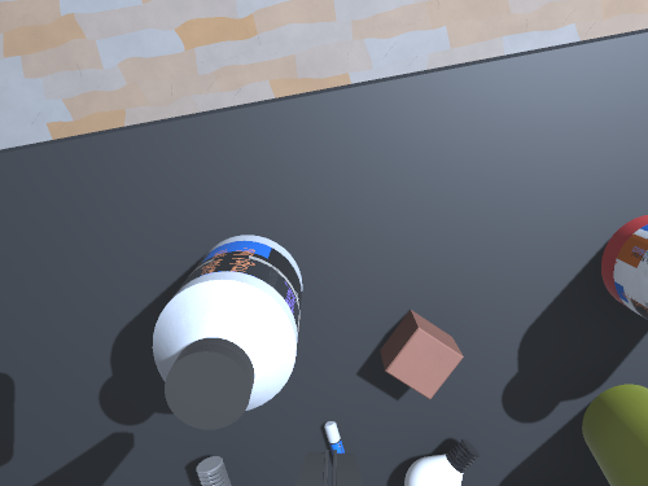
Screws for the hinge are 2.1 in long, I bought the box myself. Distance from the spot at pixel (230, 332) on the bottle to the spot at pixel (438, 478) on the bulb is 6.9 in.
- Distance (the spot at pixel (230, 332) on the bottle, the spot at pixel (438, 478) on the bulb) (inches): 6.9
